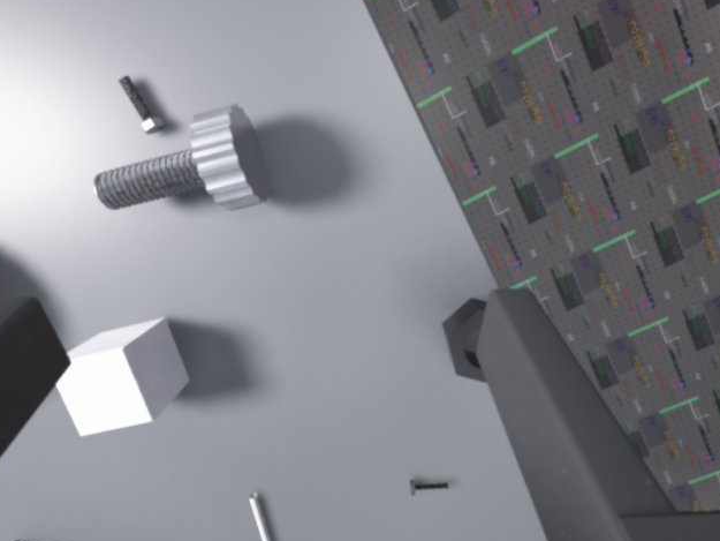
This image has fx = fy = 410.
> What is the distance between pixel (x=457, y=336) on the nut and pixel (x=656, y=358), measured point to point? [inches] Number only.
44.1
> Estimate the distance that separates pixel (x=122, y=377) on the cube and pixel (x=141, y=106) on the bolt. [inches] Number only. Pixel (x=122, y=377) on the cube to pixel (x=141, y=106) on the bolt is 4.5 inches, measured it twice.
4.5
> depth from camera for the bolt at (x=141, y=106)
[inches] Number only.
6.7
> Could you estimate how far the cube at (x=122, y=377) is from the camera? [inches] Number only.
6.7
